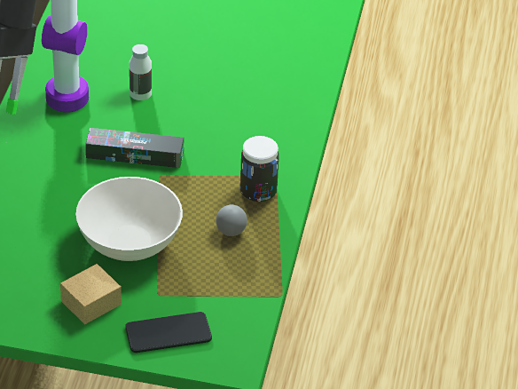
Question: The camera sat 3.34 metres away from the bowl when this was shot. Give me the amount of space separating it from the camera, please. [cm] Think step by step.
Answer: Depth = 334.0 cm, as given
There's nothing to calculate: the depth is 334.0 cm.
